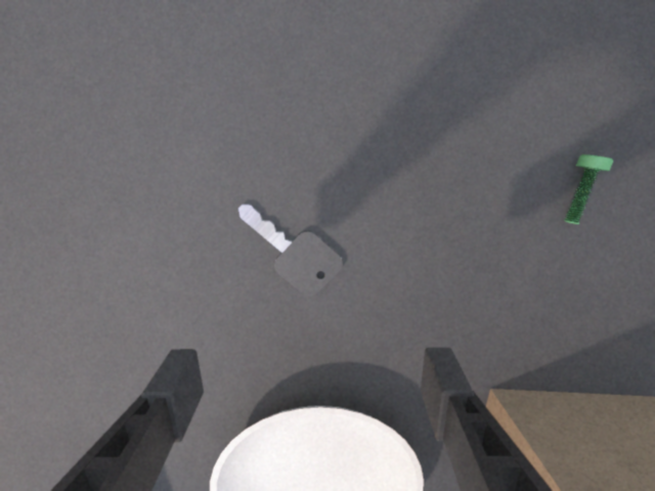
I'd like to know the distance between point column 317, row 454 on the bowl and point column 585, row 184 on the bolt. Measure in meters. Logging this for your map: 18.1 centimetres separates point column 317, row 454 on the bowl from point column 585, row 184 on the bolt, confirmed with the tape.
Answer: 0.181 m.
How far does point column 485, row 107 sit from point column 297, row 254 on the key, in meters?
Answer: About 0.098 m.
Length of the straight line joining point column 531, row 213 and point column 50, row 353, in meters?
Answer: About 0.232 m.
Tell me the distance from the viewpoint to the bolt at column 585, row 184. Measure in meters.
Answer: About 0.144 m.
